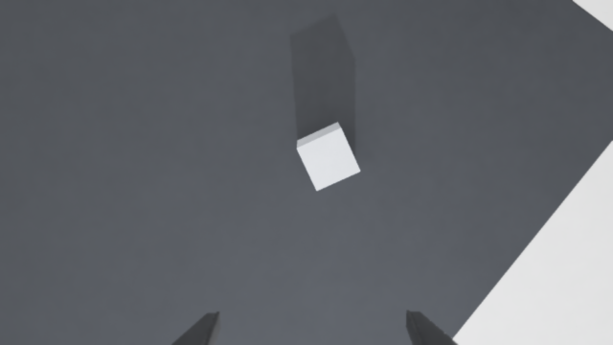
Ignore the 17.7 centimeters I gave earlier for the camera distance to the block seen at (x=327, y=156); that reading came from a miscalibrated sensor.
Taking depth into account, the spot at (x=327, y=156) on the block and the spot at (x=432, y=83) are 10.4 centimeters apart.
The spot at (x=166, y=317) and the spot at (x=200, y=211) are 10.4 centimeters apart.
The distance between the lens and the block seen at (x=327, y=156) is 34.6 centimeters.
